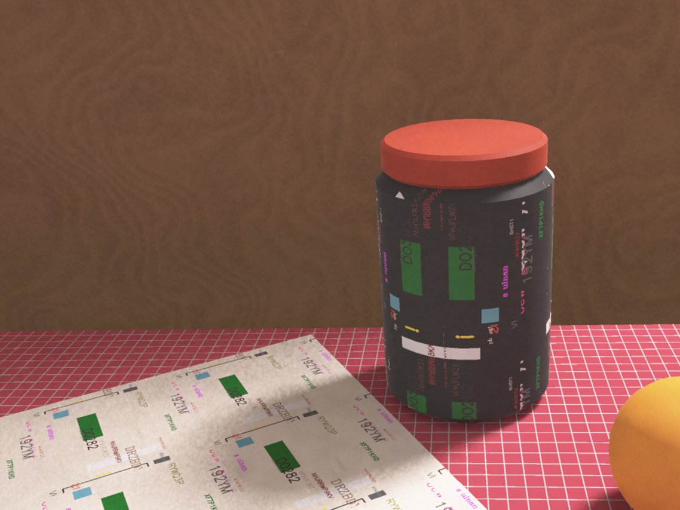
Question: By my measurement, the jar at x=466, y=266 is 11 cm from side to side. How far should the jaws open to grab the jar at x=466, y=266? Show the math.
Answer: Actual span ≈ 11.0 cm, as given
Answer: 11.0 cm
